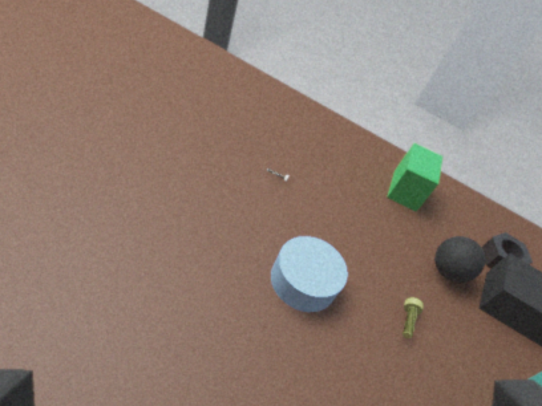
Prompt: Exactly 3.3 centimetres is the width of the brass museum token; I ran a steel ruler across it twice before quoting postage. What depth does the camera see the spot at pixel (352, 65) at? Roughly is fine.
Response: ~267 centimetres

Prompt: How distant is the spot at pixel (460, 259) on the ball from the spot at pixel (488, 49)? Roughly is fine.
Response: ~222 centimetres

